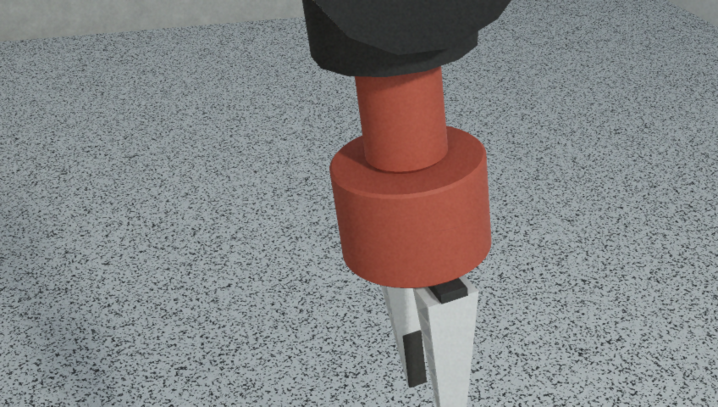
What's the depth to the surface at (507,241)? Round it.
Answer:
About 231cm.
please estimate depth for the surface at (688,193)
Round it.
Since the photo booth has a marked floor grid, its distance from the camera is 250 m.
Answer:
I think there's been a mix-up: it looks like 252cm, not 250 m.
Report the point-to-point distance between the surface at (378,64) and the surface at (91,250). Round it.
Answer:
About 200cm.
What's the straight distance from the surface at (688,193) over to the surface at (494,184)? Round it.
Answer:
About 54cm.
